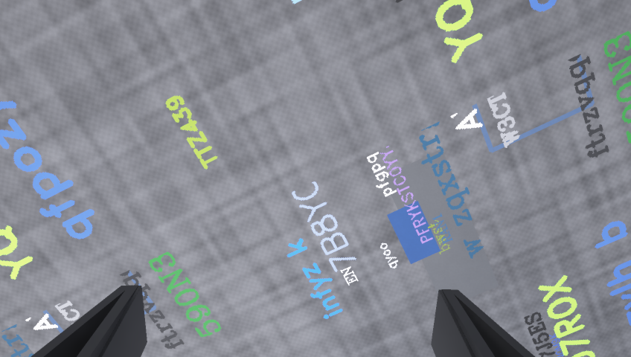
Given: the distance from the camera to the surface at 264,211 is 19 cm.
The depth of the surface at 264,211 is 19 cm.
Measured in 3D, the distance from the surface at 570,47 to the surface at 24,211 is 21.1 cm.
